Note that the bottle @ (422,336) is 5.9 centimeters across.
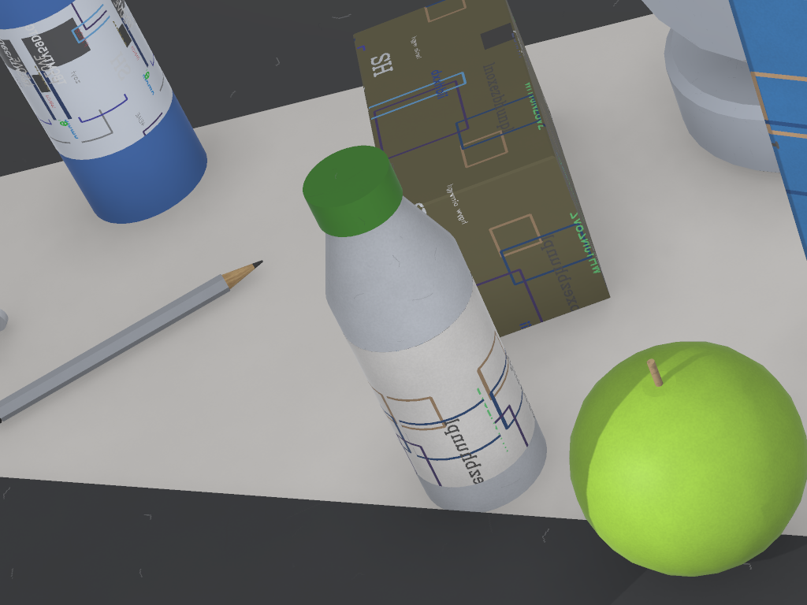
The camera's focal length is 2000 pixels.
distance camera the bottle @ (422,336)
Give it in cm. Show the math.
Actual span ≈ 5.9 cm, as given
Endpoints: (356, 358), (482, 299)
Span in pixels = √((482 - 356)² + (358 - 299)²) = 139 px
Distance = focal length × actual span / span in pixels = 2000 × 5.9 / 139 = 84.9 cm
